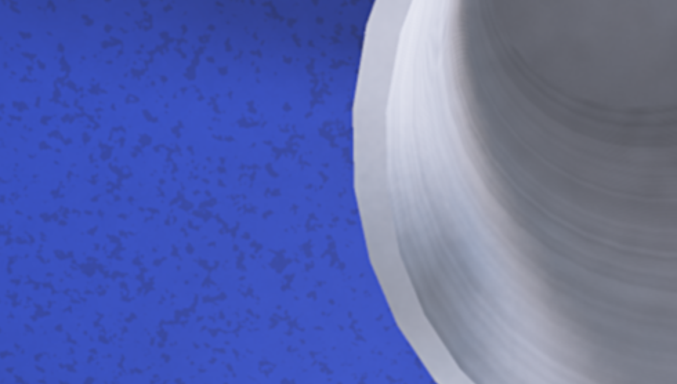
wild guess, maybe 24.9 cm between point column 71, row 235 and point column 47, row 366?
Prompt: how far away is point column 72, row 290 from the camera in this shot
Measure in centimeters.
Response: 21.5 cm

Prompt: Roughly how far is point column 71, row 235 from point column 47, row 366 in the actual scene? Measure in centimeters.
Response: 3.5 cm

